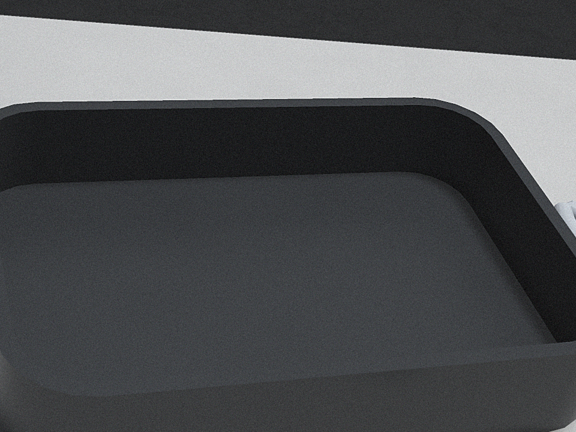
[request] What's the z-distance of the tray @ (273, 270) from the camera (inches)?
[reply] 12.7in or so.
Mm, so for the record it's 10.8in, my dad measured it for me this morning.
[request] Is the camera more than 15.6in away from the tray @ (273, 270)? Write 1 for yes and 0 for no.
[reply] 0
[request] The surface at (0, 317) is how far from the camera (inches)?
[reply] 8.6in.
